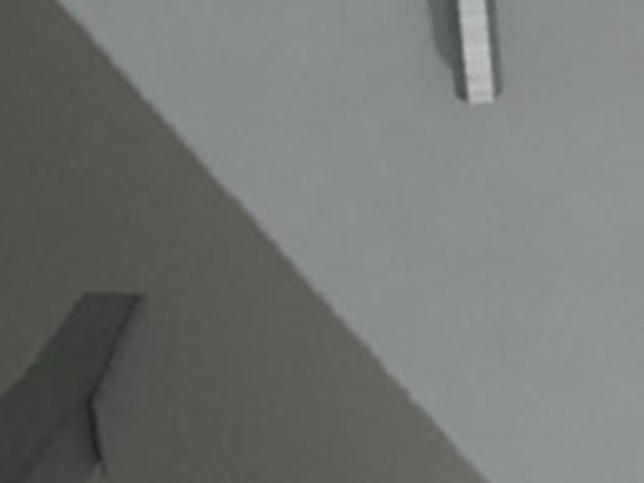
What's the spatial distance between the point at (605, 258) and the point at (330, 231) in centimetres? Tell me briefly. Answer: Taking depth into account, the point at (605, 258) and the point at (330, 231) are 6.1 centimetres apart.
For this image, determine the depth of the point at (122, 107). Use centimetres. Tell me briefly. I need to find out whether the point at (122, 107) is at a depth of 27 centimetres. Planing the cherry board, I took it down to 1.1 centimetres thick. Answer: The point at (122, 107) has a depth from the camera of 57.9 centimetres.
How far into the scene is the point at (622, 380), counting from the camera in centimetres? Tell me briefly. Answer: The point at (622, 380) is at a depth of 21.9 centimetres.
